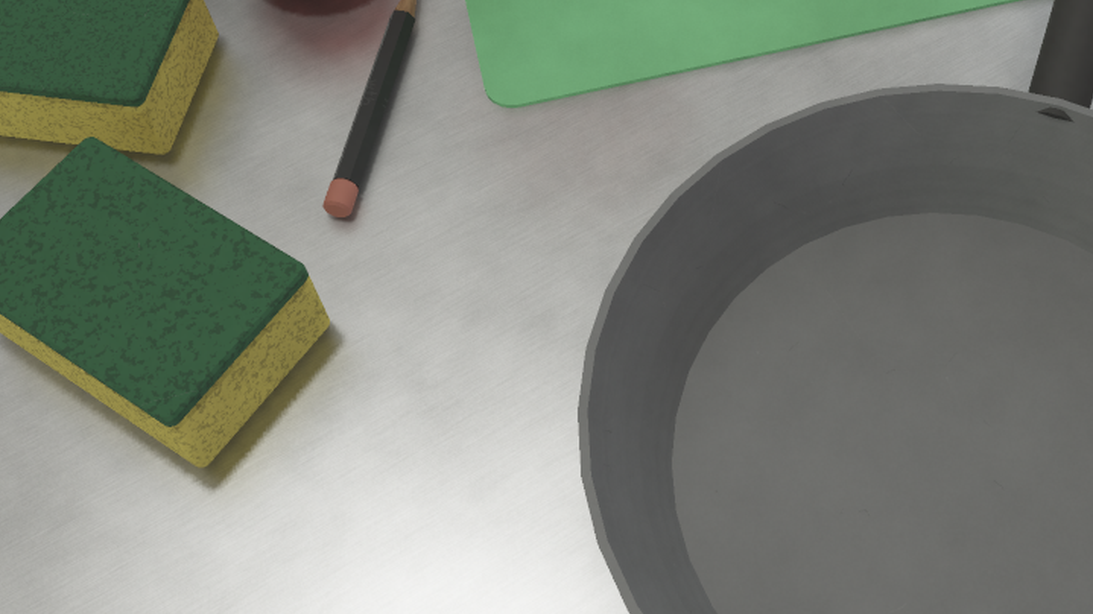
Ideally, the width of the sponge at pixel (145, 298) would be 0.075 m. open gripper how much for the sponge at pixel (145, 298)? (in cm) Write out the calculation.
Distance from the camera ≈ 48.7 cm
Opposite edges: (78, 385), (203, 202)
Apparent size = √((203 − 78)² + (385 − 202)²) = 222 px
Focal length ≈ 1490 px
Physical size = distance from the camera × apparent size ÷ focal length = 48.7 × 222 ÷ 1490 = 7.3 cm
